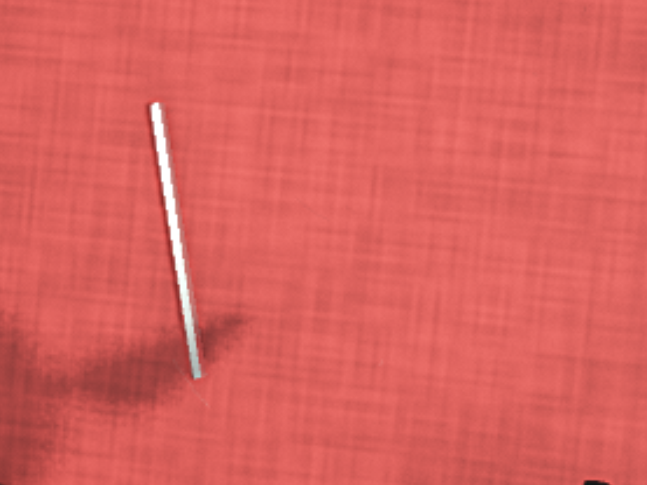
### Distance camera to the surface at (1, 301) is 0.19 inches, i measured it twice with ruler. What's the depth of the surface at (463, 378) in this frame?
Somewhere near 9.8 inches.

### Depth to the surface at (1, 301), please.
0.19 inches can't be right. It looks like about 10.1 inches.

